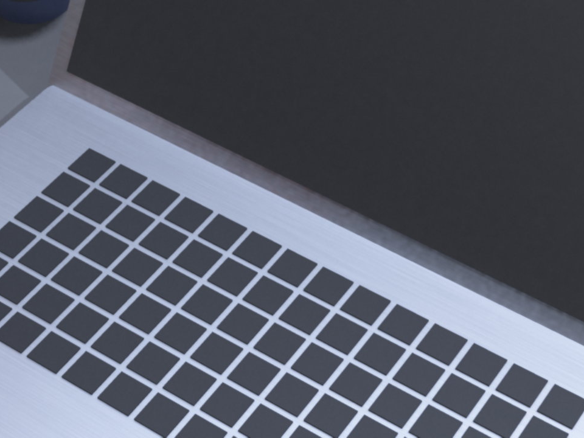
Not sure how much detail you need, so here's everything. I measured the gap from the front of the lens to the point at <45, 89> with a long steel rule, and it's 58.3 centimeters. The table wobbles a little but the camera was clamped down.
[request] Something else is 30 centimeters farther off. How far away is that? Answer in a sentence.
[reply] It works out to 88.3 centimeters.
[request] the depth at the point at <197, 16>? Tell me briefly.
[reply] 54.8 centimeters.
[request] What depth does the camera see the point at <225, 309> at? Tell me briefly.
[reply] Depth: 50.6 centimeters.
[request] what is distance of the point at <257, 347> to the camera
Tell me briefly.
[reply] 49.4 centimeters from the camera.
